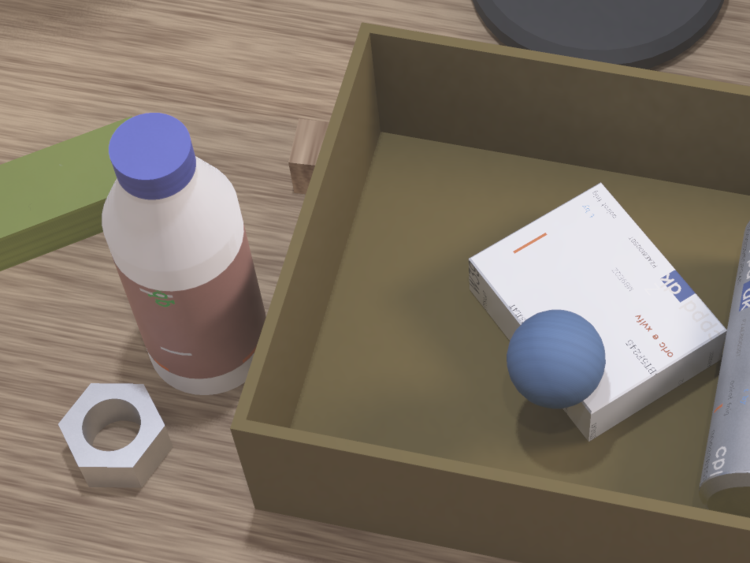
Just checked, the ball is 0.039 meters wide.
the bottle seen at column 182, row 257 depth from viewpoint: 0.674 meters
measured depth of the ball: 0.695 meters
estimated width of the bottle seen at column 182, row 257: 0.052 meters
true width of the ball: 0.039 meters
